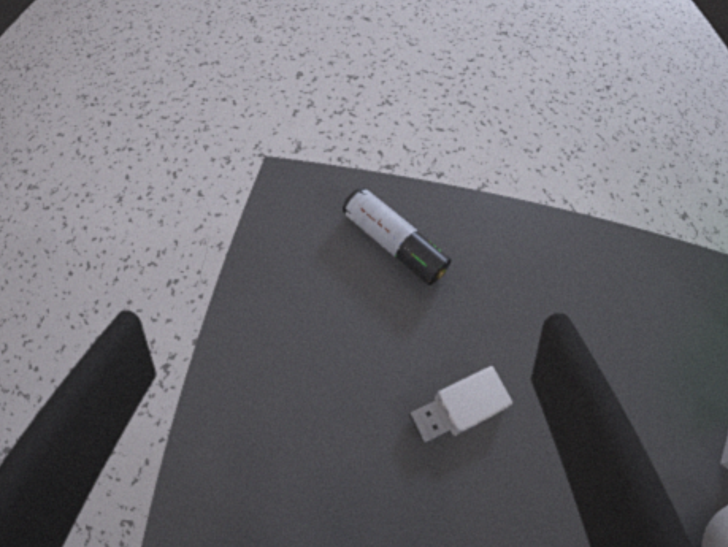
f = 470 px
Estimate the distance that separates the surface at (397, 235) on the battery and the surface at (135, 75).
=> 20.8 cm.
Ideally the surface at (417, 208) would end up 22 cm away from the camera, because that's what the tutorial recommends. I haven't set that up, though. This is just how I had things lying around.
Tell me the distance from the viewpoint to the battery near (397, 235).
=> 18.6 cm.
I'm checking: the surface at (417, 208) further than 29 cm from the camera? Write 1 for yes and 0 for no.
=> 0
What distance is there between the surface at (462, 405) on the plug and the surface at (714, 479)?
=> 12.8 cm.
